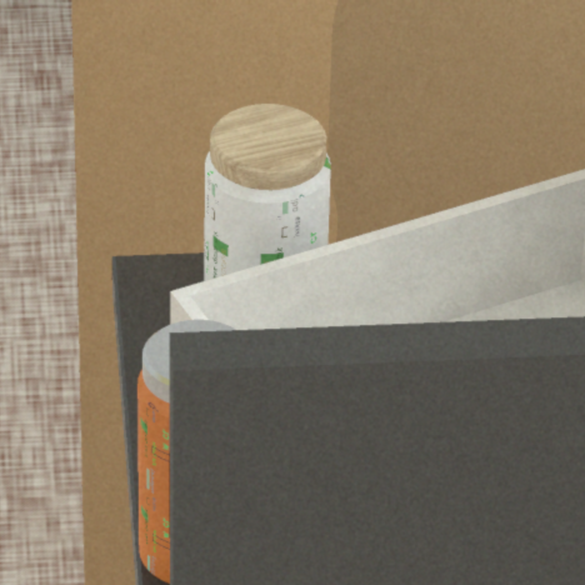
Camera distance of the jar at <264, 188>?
1.94 meters.
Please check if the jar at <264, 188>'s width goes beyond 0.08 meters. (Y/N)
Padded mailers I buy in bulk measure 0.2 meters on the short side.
N.
